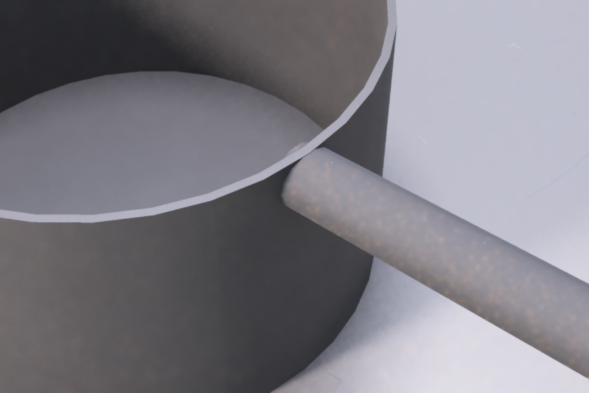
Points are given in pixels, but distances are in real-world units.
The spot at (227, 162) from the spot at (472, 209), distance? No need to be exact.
Looks like 10 centimeters.
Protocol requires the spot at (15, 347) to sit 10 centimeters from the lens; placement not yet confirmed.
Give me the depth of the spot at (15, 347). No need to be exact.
42 centimeters.
